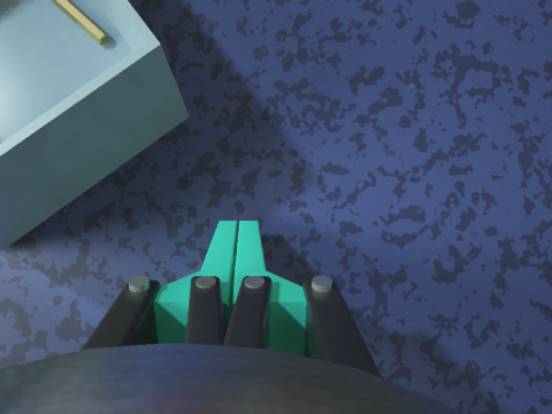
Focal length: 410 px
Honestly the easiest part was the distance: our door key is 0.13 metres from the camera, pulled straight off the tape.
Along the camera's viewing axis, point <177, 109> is 0.131 metres out.
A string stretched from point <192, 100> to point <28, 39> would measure 0.061 metres.
